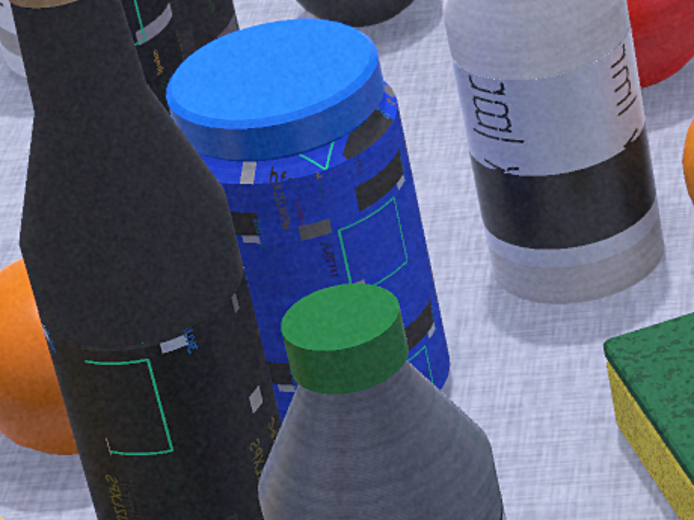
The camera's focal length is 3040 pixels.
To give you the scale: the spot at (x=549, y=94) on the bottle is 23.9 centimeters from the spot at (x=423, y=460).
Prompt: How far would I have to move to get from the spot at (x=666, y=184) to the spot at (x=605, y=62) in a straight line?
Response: 9.8 centimeters.

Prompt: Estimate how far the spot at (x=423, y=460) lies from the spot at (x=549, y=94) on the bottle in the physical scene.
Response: 23.9 centimeters.

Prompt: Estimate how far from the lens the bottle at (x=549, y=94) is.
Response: 90.9 centimeters.

